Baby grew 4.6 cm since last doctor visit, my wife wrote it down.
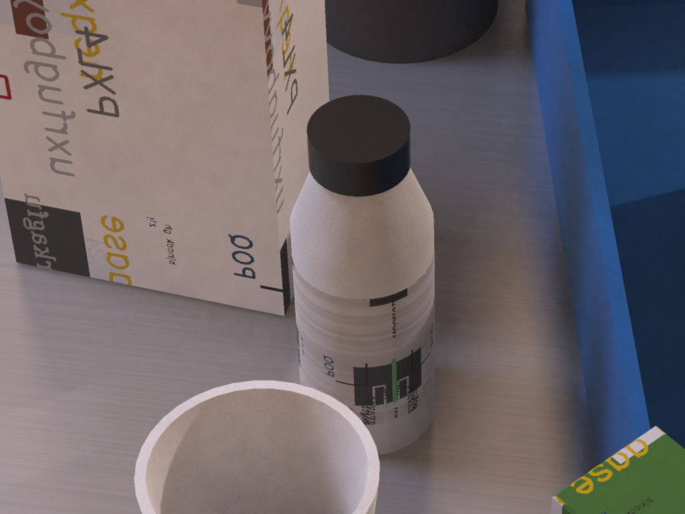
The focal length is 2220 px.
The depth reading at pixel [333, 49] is 85.6 cm.
